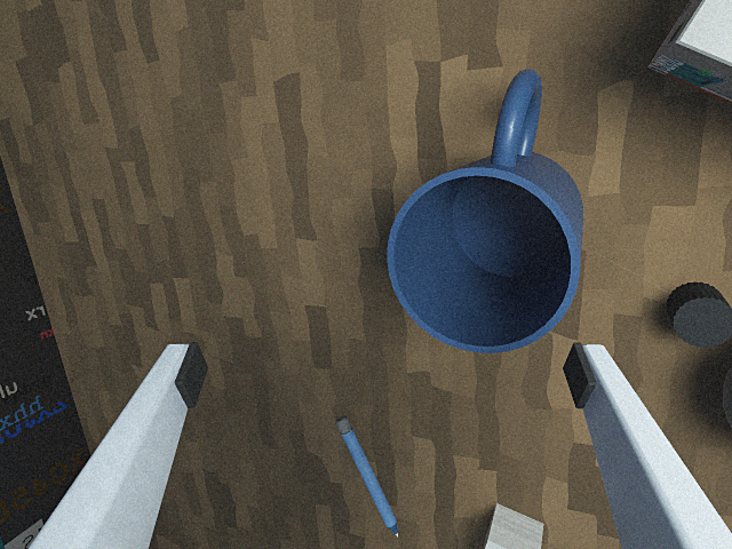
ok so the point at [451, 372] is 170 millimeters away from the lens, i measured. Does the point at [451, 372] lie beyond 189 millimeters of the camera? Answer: no
